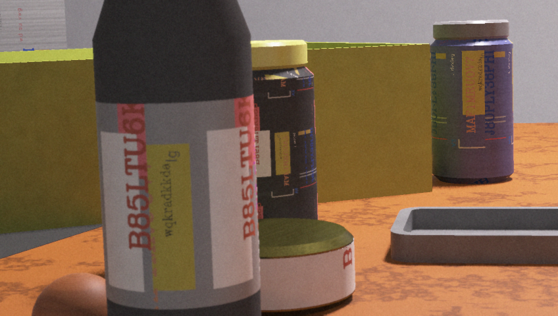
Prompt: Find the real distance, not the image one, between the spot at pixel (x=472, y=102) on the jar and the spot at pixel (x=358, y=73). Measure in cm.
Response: 11.3 cm

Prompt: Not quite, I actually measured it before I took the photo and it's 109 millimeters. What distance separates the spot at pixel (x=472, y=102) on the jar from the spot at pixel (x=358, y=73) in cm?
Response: 10.9 cm

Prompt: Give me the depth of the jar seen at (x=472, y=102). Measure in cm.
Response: 87.6 cm

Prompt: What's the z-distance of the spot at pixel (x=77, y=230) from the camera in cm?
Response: 74.7 cm

